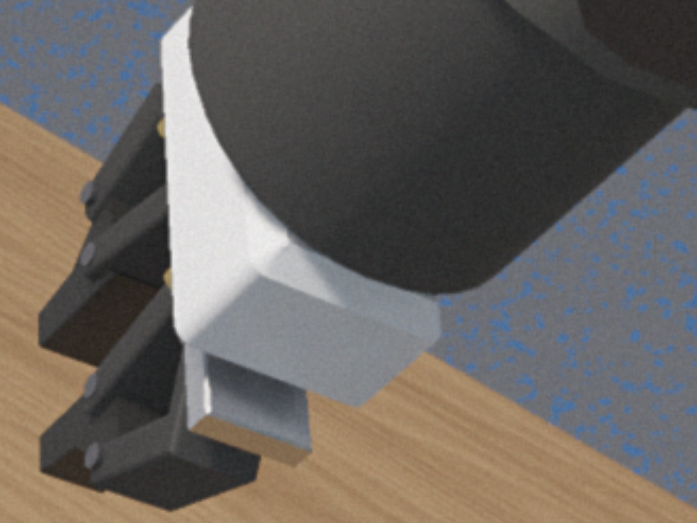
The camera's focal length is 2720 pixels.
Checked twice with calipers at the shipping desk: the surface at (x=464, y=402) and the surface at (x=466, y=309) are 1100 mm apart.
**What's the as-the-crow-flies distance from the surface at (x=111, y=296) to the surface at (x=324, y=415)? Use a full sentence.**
In the real scene, the surface at (x=111, y=296) and the surface at (x=324, y=415) are separated by 399 mm, point to point.

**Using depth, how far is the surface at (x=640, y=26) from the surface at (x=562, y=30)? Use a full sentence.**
The direct distance between the surface at (x=640, y=26) and the surface at (x=562, y=30) works out to 13 mm.

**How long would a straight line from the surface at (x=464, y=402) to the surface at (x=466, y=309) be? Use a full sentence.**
The Euclidean distance from the surface at (x=464, y=402) to the surface at (x=466, y=309) measures 1100 mm.

